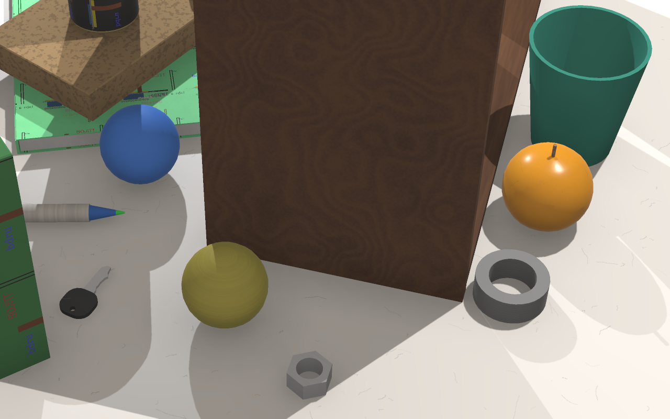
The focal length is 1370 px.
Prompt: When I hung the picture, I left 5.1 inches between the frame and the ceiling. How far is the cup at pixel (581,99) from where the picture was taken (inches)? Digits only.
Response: 37.8

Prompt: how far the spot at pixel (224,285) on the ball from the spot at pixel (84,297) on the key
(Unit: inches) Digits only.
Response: 4.3

